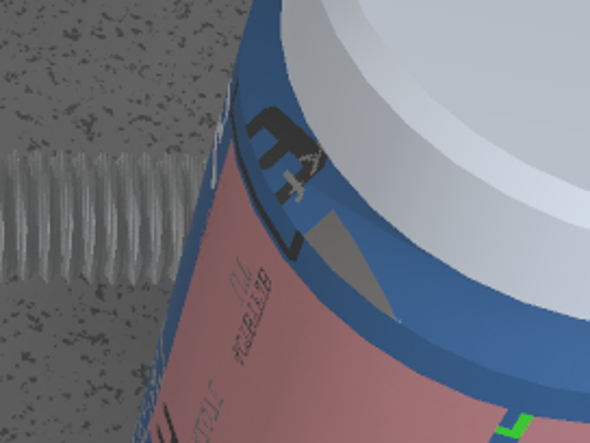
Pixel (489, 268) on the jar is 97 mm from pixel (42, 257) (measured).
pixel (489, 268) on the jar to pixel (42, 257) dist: 97 mm
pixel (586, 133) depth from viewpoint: 110 mm
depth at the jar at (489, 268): 113 mm
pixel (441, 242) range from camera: 113 mm
